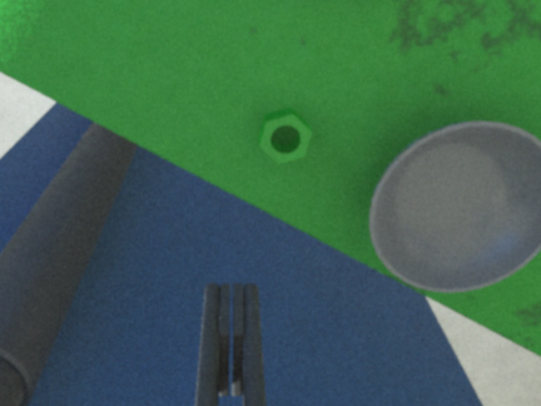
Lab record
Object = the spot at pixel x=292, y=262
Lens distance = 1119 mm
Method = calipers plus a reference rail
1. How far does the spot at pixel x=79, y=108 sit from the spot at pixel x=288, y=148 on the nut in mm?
151 mm
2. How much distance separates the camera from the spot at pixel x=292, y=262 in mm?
1119 mm
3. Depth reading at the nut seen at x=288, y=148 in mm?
388 mm
